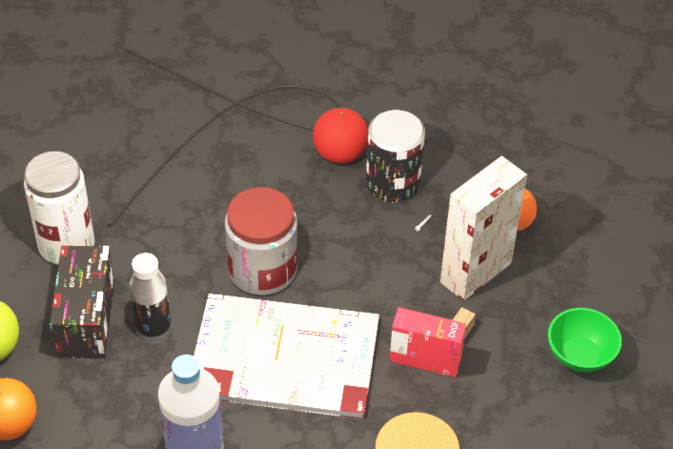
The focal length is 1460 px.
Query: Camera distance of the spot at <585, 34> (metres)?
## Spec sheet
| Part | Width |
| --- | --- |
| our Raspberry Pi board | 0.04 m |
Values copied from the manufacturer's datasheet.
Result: Close to 2.18 m.
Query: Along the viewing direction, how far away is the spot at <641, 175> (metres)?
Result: 2 m.
